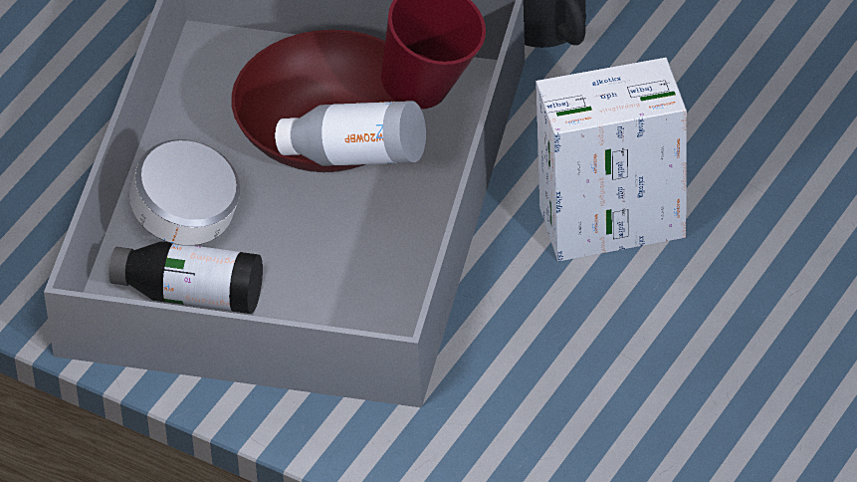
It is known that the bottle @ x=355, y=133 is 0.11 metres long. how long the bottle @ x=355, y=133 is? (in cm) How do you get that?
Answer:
Real size = 11.0 cm (your figure)
There's nothing to calculate: the length is 11.0 cm.
